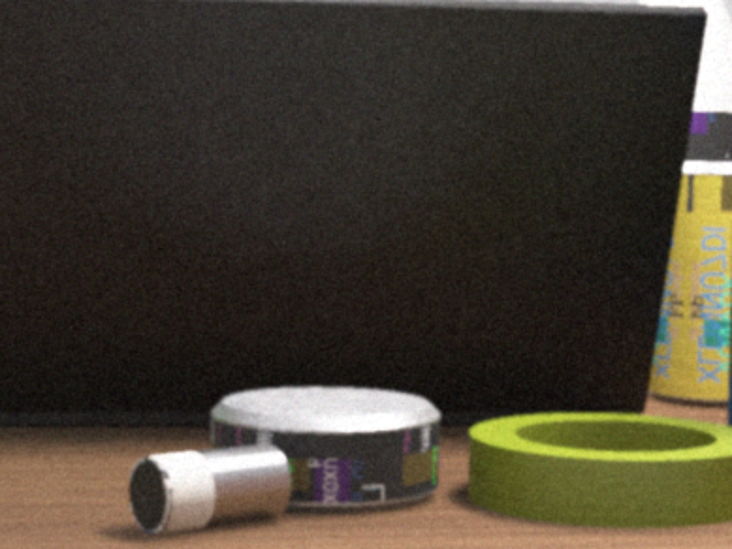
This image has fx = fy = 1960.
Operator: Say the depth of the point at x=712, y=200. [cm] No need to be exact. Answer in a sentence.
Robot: The distance between the lens and the point at x=712, y=200 is 96 centimetres.
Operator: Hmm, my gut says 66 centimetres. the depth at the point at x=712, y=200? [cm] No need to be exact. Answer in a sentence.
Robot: The z-distance from the camera to the point at x=712, y=200 is 96 centimetres.
